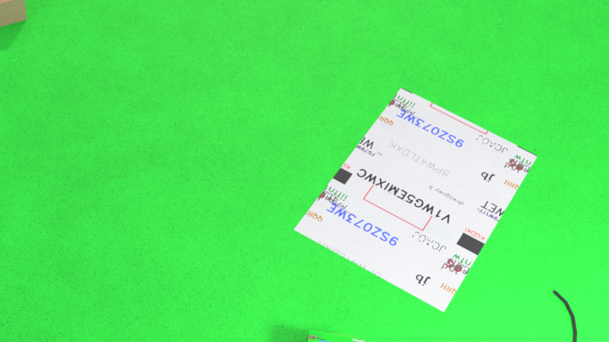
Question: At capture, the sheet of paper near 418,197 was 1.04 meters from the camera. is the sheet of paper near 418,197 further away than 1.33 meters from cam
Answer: No.

